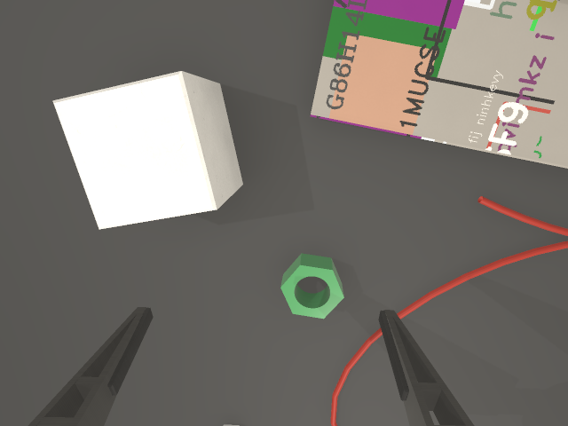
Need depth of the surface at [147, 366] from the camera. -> about 238 millimetres
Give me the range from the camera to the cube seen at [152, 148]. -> about 134 millimetres
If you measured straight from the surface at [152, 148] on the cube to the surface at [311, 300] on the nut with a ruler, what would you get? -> about 126 millimetres
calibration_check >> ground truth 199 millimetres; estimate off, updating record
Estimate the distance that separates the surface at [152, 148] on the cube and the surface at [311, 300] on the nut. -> 199 millimetres
